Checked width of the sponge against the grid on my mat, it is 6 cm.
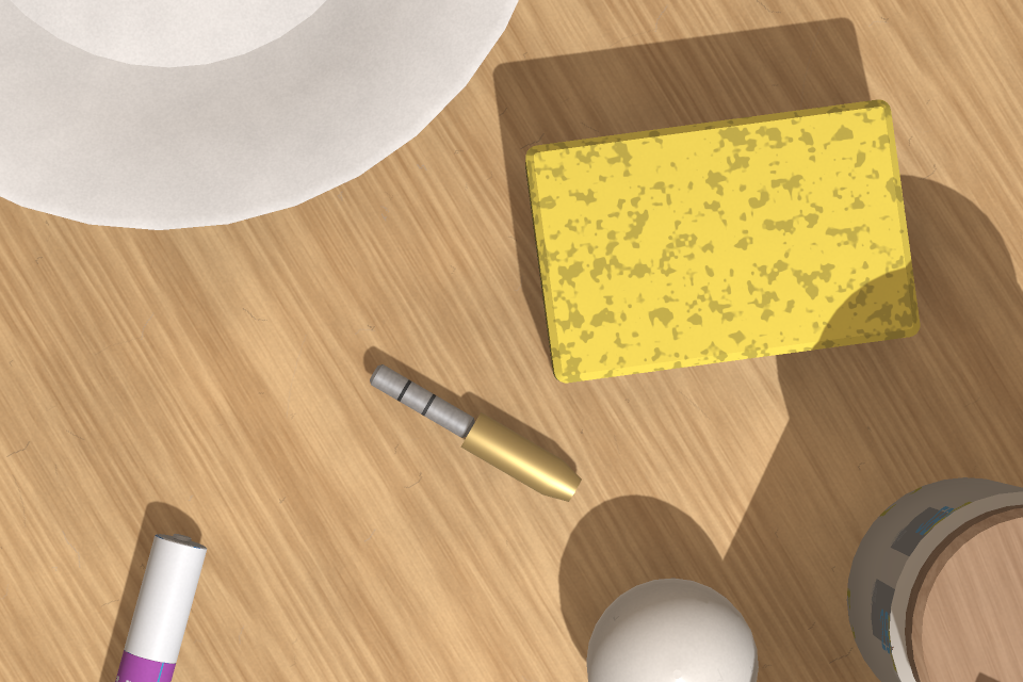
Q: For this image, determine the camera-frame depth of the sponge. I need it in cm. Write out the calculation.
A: Real size ~ 6.0 cm (from the question)
Opposite edges: (706, 122), (737, 359)
Size in the image = sqrt((737 - 706)**2 + (359 - 122)**2) = 239 px
Focal length ~ 2690 px
Depth = focal length * real size / size in the image = 2690 * 6.0 / 239 = 67.5 cm
